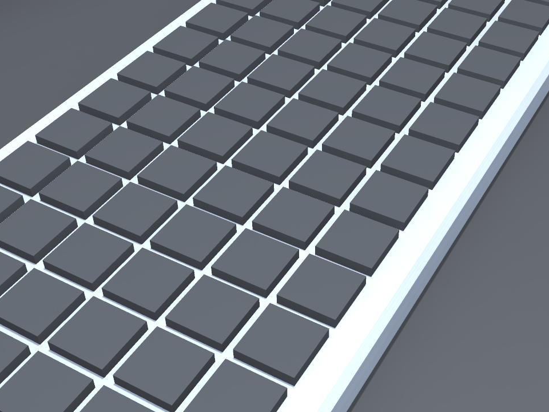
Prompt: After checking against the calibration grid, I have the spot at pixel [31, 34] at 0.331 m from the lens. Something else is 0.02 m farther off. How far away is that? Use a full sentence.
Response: That comes to 0.351 m.

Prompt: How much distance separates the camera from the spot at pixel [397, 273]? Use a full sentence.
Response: The camera is separated from the spot at pixel [397, 273] by 0.212 m.

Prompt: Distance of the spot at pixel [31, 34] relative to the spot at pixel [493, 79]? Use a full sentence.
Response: The segment joining the spot at pixel [493, 79] and the spot at pixel [31, 34] has a length of 0.177 m.

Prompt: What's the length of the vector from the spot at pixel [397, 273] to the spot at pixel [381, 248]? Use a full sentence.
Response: A string stretched from the spot at pixel [397, 273] to the spot at pixel [381, 248] would measure 0.008 m.

